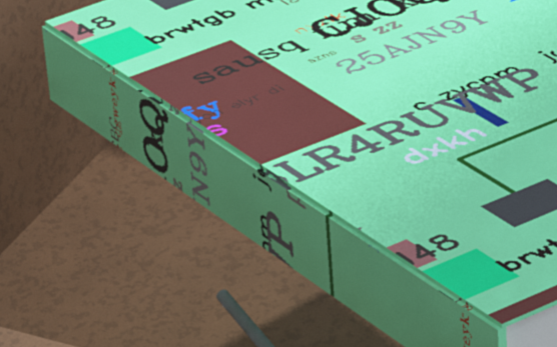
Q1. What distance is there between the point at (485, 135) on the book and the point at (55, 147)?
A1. 21.6cm

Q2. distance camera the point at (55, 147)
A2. 85.9cm

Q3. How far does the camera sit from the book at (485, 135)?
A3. 67cm

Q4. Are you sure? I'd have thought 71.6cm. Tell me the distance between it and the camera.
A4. 67cm

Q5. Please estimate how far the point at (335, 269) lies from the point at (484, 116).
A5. 5.3cm

